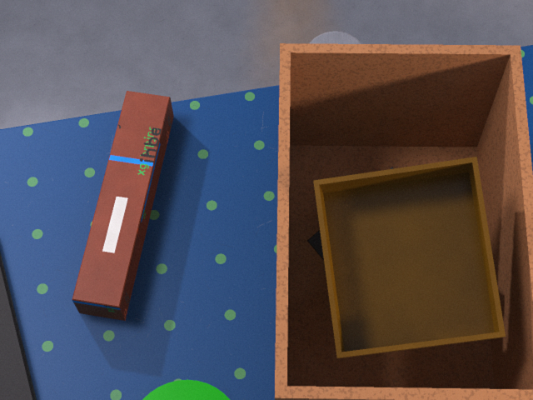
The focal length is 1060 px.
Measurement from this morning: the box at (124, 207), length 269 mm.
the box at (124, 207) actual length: 269 mm
